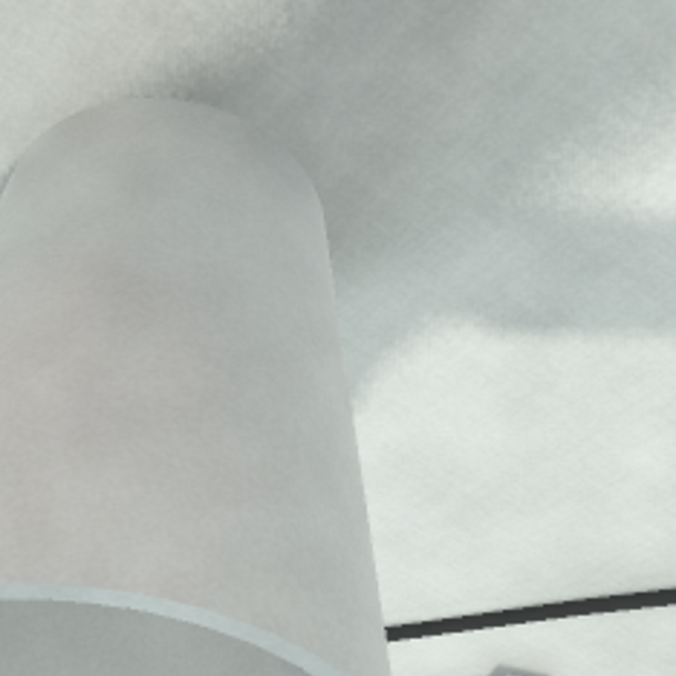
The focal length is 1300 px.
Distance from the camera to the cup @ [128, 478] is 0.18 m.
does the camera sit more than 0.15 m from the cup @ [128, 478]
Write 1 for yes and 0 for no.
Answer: 1
